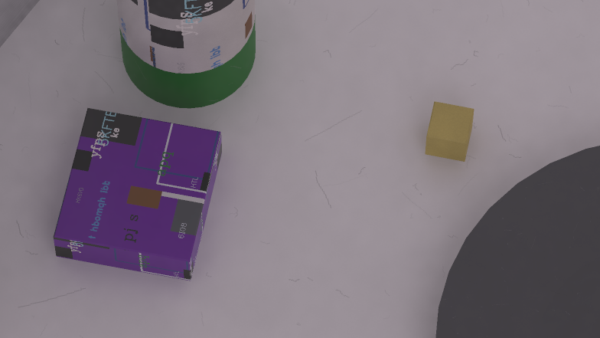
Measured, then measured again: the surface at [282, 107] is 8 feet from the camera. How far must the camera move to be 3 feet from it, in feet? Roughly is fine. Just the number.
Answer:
5
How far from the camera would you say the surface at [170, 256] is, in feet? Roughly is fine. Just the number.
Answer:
8
